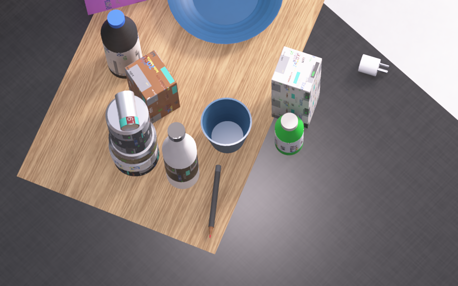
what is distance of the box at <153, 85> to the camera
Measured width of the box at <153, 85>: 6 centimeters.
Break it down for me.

Actual size = 6.0 cm (your figure)
Endpoints: (138, 96), (171, 74)
Size in pixels = sqrt((171 - 138)**2 + (96 - 74)**2) = 40 px
Focal length ~ 1770 px
Depth = focal length * actual size / size in pixels = 1770 * 6.0 / 40 = 265.5 cm
